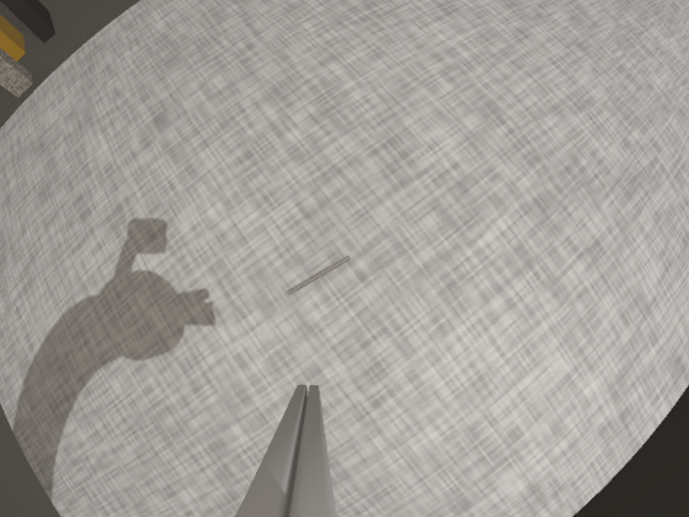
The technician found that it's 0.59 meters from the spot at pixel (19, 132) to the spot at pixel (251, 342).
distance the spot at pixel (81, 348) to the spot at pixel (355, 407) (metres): 0.36
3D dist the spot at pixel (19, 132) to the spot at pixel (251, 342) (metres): 0.59
